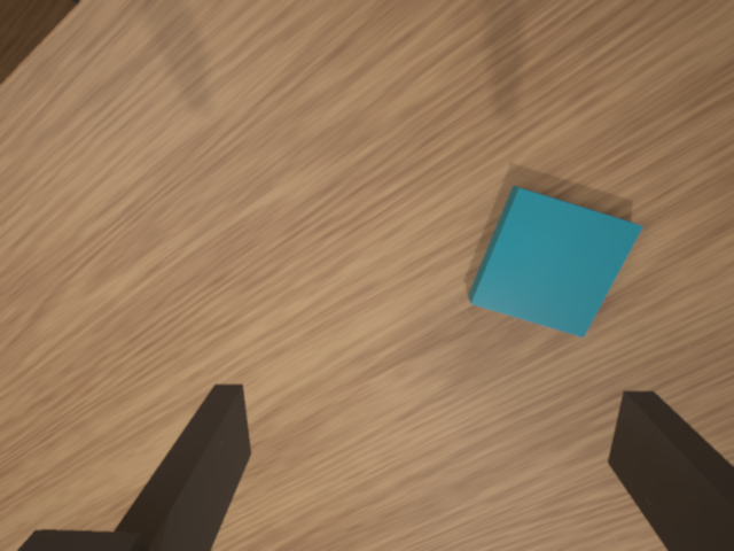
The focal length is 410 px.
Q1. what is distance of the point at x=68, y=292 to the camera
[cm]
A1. 21.7 centimeters

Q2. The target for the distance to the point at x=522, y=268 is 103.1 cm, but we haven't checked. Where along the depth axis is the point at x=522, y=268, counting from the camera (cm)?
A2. 18.5 centimeters

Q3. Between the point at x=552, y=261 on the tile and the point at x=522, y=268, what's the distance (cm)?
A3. 1.3 centimeters

